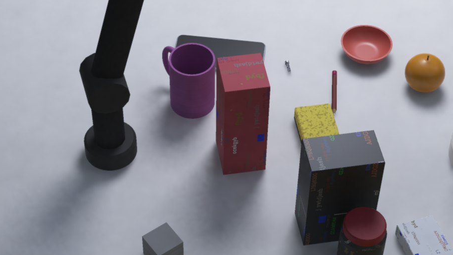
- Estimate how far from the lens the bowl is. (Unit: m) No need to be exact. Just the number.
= 1.9
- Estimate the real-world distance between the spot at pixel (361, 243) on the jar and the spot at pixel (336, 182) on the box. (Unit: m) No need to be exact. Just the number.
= 0.1
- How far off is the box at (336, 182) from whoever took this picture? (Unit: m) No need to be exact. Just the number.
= 1.5
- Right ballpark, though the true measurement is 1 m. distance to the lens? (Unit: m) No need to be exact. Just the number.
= 1
